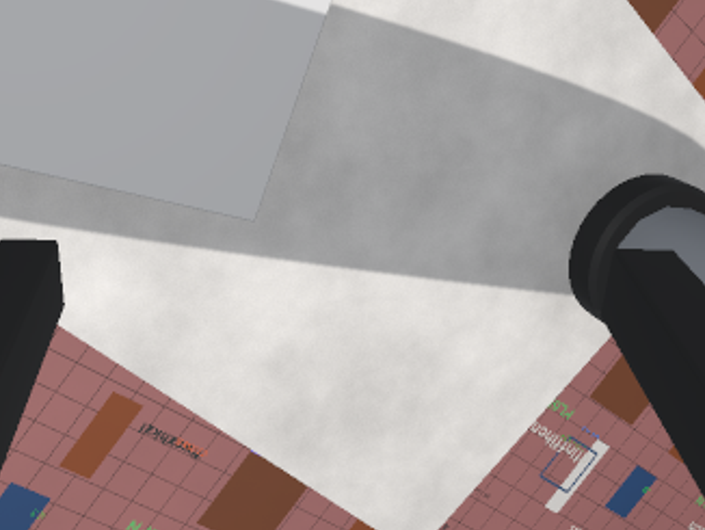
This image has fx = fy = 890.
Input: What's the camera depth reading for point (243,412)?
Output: around 46.1 cm
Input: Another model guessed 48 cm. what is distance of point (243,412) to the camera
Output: around 46.1 cm
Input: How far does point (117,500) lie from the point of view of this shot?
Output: around 45.5 cm
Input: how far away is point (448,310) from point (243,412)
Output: around 12.2 cm
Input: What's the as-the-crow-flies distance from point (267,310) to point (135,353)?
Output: around 6.8 cm
